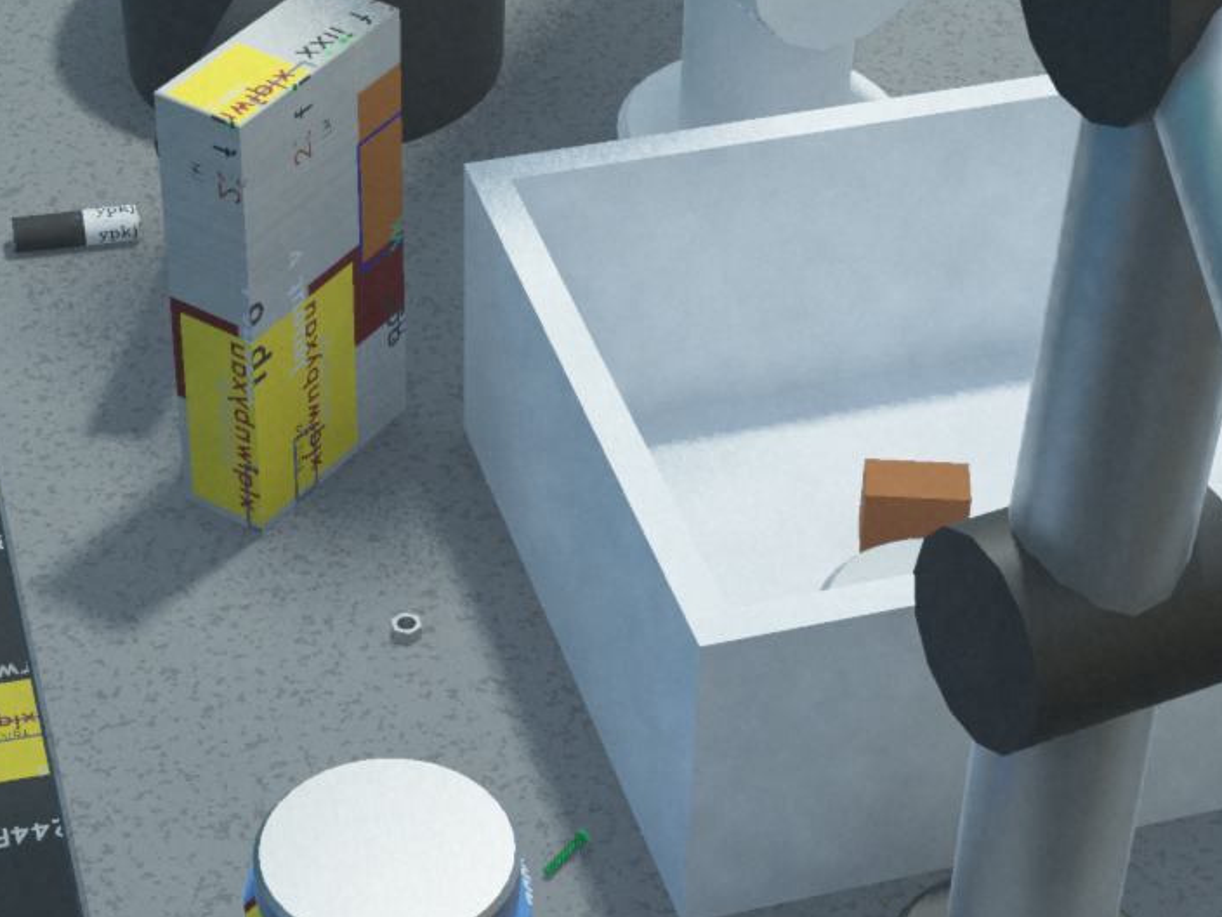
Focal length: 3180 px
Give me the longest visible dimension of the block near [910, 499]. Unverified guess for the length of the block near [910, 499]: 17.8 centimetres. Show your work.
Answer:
Depth: about 112.4 cm
Opposite edges: (860, 506), (969, 506)
Size in the image = 969 - 860 = 109 px
True size = depth * size in the image / focal length = 112.4 * 109 / 3180 = 3.9 cm
